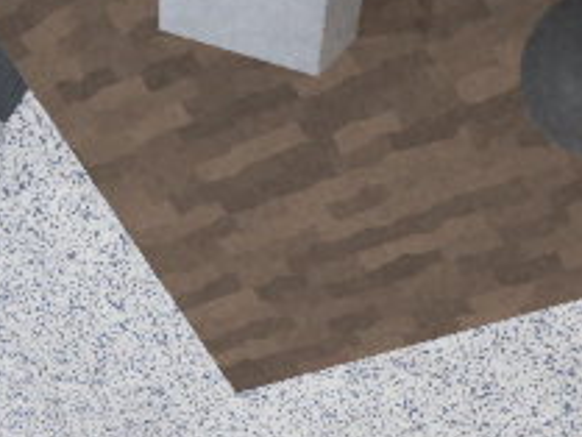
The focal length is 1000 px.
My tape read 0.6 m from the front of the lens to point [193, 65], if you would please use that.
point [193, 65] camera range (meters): 0.6
